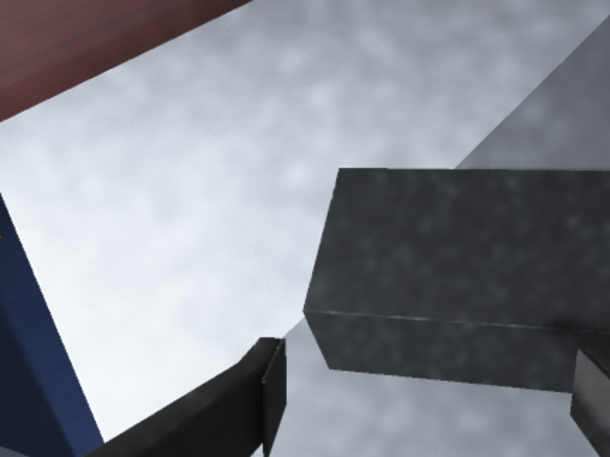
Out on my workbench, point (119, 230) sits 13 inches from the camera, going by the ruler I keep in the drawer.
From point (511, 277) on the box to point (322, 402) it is 4 inches.
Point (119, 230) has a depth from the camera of 13 inches.
